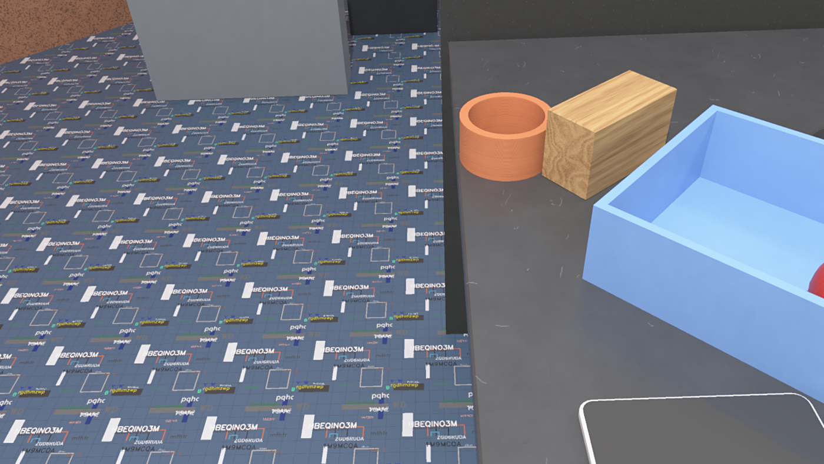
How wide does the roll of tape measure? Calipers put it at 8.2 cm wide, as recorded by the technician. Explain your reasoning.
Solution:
True size ≈ 8.2 cm (given)
So the width is 8.2 cm.
